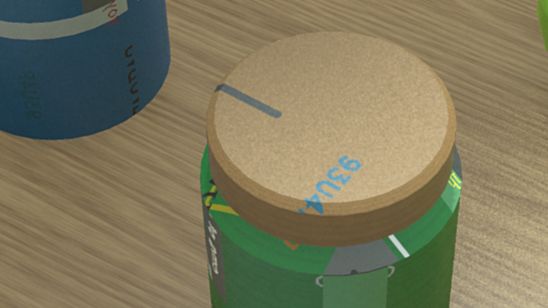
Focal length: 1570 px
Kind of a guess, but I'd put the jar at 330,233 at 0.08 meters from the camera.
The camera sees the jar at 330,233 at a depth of 0.35 meters.
